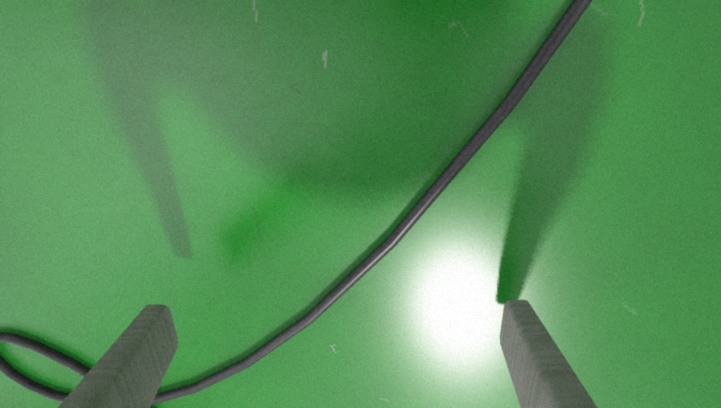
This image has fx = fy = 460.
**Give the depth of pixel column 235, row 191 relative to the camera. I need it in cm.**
It's about 11.9 cm away.

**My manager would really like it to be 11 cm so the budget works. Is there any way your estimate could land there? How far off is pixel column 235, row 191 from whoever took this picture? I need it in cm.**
The depth is 11.9 cm.

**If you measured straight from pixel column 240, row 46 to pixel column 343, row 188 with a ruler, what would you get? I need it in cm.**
Around 4 cm, point to point.

